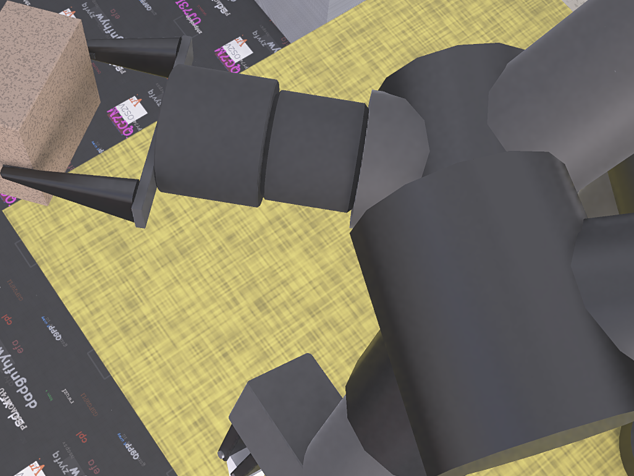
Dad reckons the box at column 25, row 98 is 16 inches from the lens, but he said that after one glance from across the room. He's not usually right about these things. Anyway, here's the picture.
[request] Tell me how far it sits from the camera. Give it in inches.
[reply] ~19 inches.
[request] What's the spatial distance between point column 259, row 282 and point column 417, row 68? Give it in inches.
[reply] ~15 inches.
